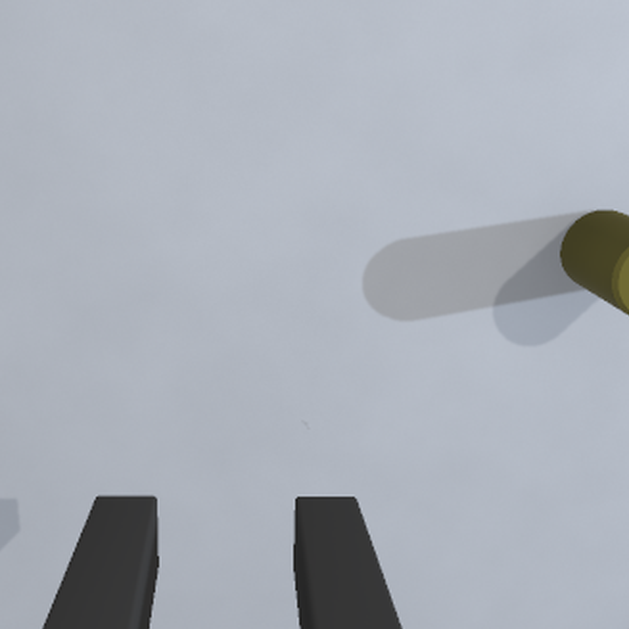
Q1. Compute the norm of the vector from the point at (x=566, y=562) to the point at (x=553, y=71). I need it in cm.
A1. About 17.2 cm.

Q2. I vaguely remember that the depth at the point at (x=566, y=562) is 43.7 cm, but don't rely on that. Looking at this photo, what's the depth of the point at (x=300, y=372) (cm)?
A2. About 24 cm.

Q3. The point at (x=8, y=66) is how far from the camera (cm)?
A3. About 19.6 cm.

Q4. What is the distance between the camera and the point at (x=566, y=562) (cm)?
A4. About 27.7 cm.

